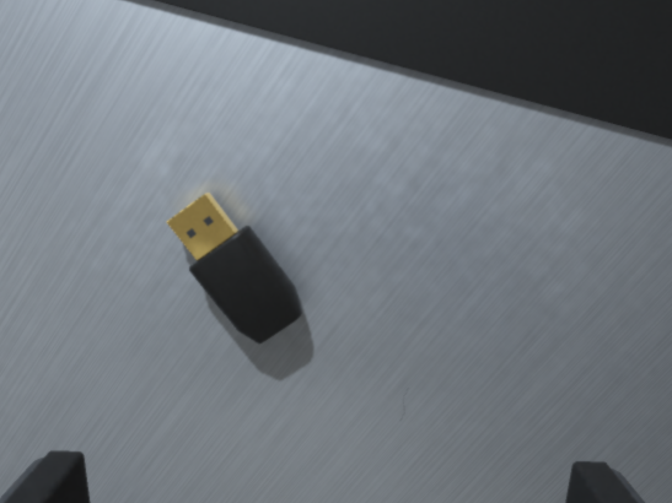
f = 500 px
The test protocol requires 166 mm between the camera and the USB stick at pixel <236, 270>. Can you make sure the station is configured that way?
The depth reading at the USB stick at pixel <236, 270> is 120 mm.
